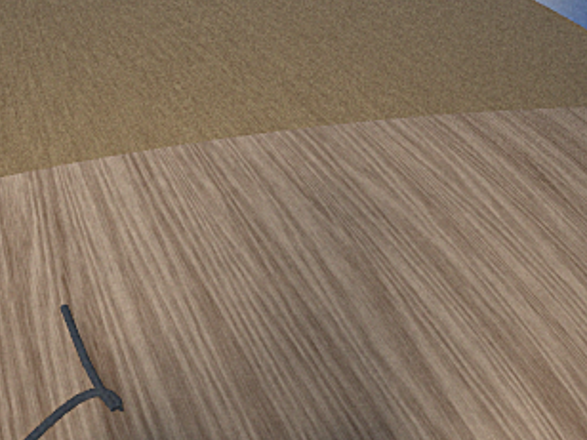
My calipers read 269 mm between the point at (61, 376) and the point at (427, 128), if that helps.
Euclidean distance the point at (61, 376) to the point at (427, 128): 269 mm.
